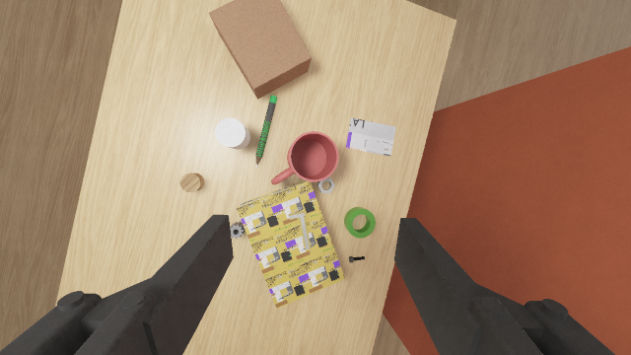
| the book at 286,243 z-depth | 373 millimetres |
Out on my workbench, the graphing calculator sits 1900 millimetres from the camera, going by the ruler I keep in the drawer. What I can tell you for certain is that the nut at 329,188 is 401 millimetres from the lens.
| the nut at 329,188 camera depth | 401 millimetres |
